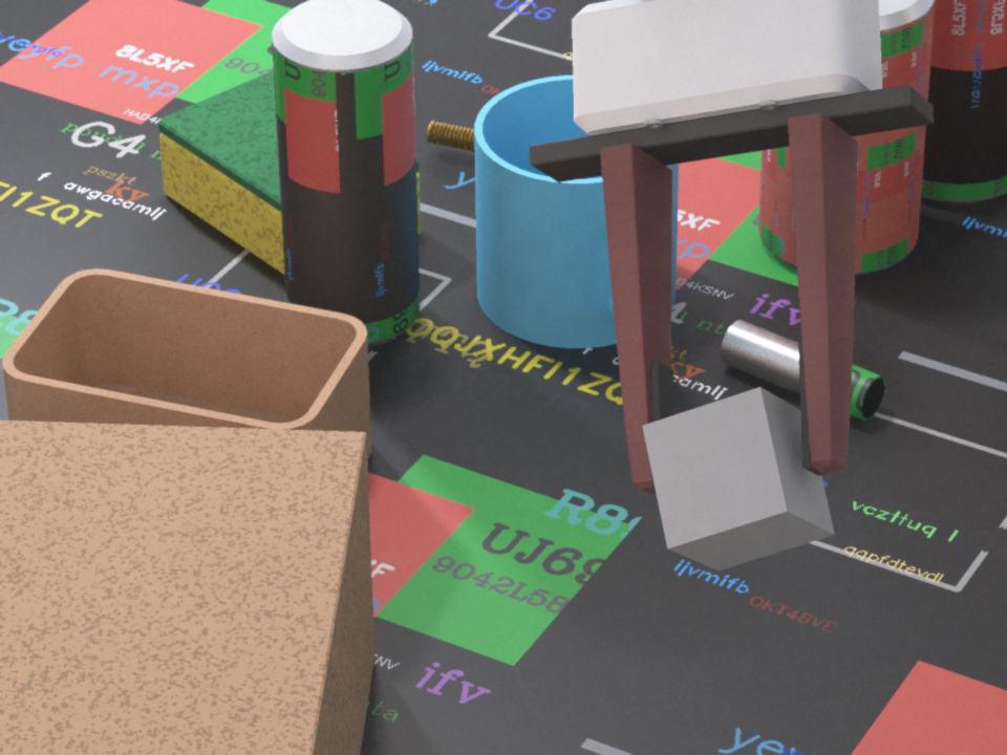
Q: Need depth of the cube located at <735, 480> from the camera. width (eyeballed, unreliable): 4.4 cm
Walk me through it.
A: Real size ≈ 4.0 cm
Edge pixels: (659, 503), (801, 459)
Size in the image = sqrt((801 - 659)^2 + (503 - 459)^2) = 149 px
Focal length ≈ 3510 px
Distance from the camera = focal length * real size / size in the image = 3510 * 4.0 / 149 = 94.2 cm
